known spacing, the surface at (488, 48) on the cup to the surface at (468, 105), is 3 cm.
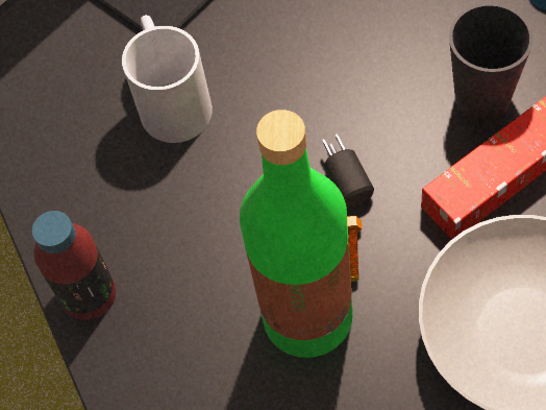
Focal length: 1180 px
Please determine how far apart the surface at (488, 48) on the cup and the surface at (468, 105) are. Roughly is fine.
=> 3 cm
